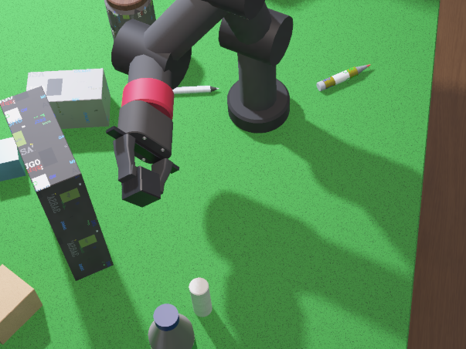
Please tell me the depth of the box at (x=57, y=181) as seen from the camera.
About 103.4 cm.

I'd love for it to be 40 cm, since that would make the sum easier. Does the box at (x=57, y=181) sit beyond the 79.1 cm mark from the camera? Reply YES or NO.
YES.

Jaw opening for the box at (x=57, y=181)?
About 5.8 cm.

